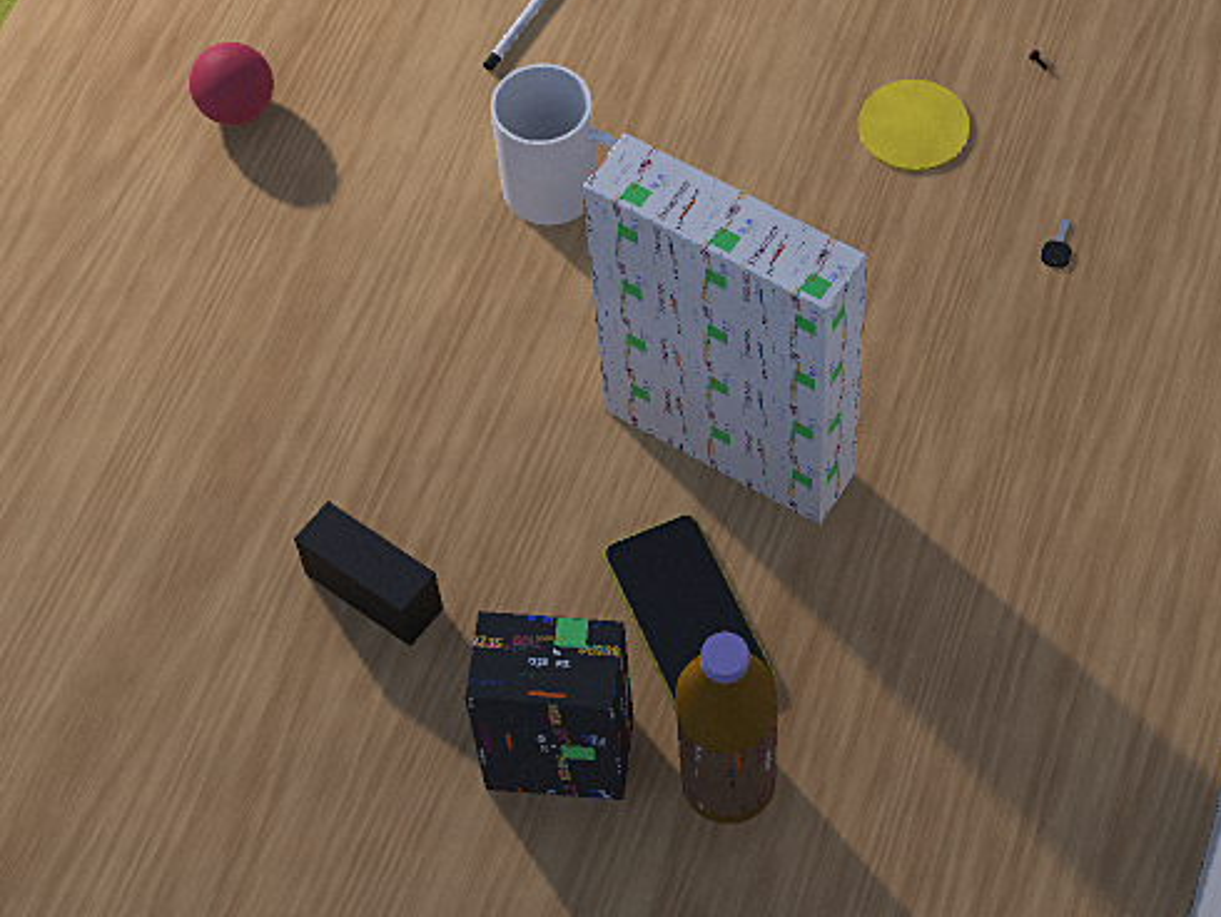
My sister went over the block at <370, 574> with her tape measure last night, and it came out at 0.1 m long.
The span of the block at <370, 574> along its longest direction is 0.1 m.
